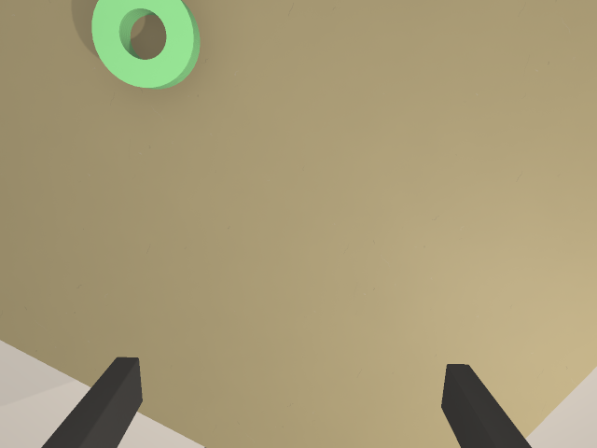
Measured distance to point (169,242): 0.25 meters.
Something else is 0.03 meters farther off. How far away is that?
0.28 meters
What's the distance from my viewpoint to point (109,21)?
0.204 meters
